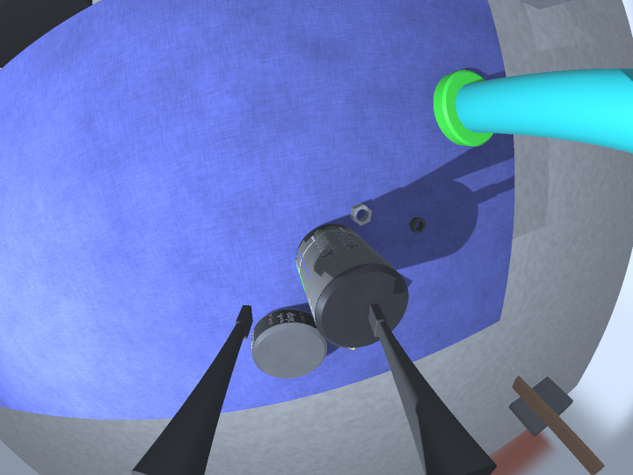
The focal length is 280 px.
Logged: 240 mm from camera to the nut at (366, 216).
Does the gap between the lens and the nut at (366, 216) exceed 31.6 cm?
No.
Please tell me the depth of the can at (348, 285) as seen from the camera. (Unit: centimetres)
15.5 cm.
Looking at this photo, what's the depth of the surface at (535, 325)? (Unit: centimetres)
143 cm.
